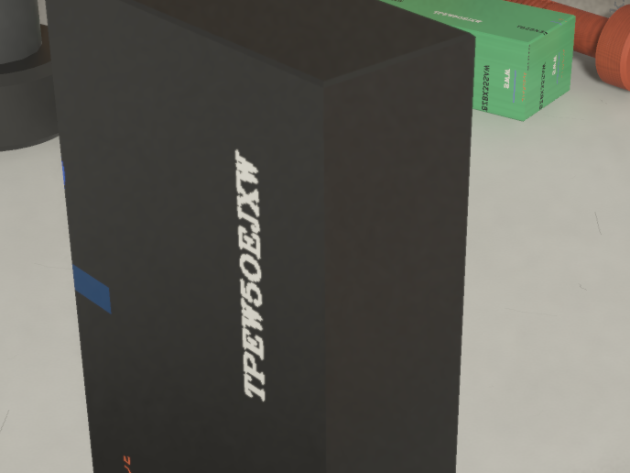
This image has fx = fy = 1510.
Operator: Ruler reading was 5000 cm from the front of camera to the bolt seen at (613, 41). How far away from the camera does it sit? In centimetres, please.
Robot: I think there's been a mix-up: it looks like 69.1 cm, not 5000 cm.
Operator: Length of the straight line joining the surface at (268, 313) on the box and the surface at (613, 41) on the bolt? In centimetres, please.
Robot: 43.1 cm
